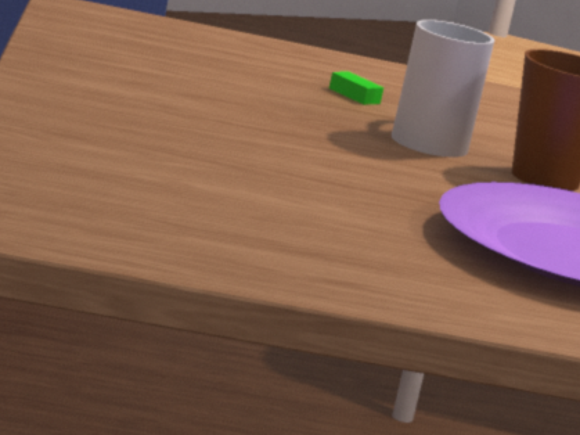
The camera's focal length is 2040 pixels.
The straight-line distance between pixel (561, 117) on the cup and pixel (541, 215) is 0.11 m.
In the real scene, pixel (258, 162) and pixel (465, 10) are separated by 3.68 m, point to point.
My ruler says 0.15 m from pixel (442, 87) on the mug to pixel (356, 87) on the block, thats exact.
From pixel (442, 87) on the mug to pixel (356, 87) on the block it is 0.15 m.
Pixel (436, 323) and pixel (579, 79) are 0.39 m apart.
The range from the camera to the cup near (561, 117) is 1.67 m.
